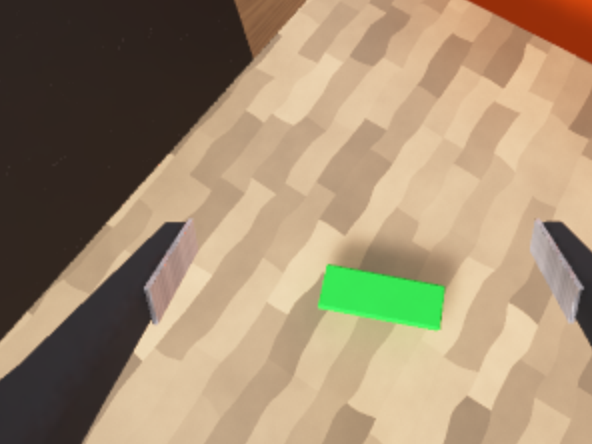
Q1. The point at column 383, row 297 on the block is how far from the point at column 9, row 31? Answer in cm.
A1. 51.5

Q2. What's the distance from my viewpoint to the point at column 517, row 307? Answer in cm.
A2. 38.7

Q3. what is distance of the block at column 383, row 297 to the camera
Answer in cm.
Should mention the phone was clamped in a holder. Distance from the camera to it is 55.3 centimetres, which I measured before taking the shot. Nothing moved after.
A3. 55.3

